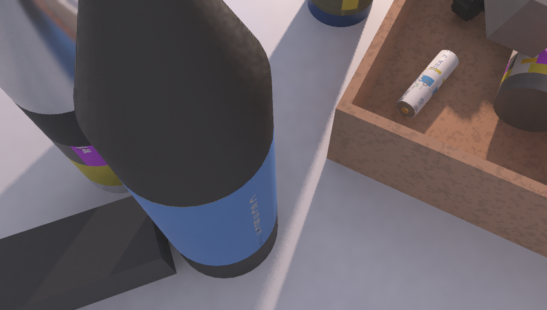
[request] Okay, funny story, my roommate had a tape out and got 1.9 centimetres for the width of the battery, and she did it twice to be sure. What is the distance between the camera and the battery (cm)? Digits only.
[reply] 41
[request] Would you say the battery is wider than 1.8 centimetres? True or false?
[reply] True
